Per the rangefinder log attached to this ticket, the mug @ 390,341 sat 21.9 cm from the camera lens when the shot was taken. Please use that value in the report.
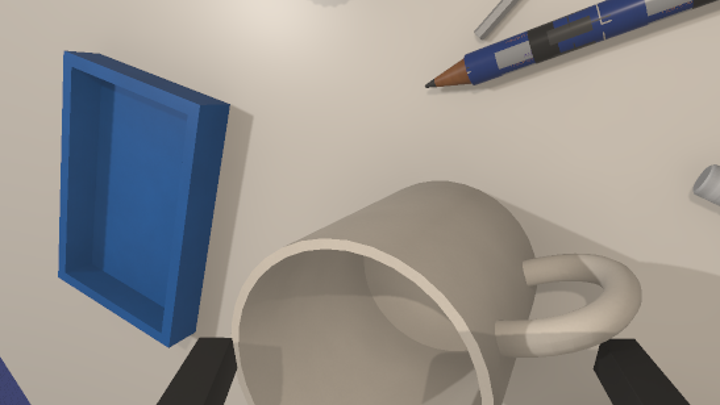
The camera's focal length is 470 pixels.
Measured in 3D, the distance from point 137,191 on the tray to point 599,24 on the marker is 26.4 cm.
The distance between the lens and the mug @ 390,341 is 21.9 cm.
